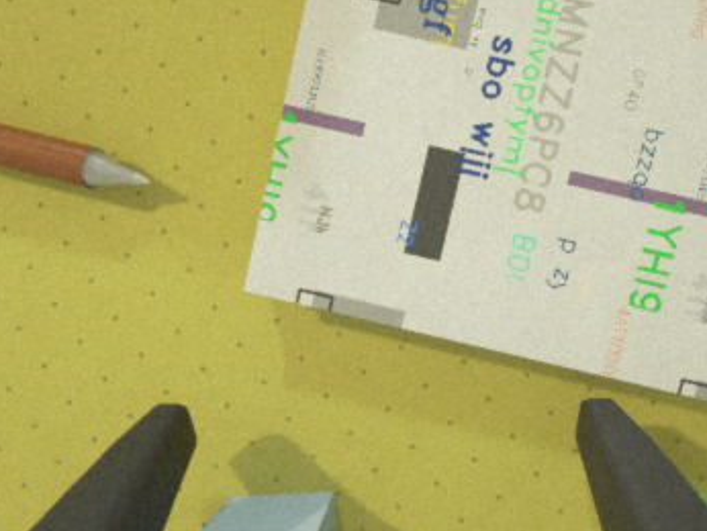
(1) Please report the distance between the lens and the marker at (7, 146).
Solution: 167mm.
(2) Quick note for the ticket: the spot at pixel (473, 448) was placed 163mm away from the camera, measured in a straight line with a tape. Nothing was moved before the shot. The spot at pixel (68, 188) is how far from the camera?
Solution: 177mm.
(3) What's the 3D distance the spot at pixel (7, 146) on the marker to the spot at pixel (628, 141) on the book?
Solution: 165mm.
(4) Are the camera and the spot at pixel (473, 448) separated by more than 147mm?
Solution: Yes.
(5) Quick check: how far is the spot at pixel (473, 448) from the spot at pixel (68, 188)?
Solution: 140mm.
